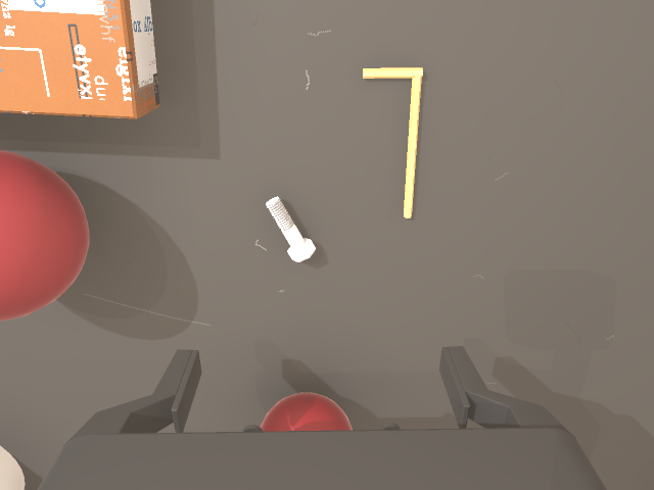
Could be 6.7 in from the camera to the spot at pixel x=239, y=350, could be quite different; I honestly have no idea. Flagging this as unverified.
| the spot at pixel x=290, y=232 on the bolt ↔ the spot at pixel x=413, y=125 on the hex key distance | 2.4 in |
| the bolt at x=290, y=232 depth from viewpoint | 7.2 in |
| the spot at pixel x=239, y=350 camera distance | 8.5 in |
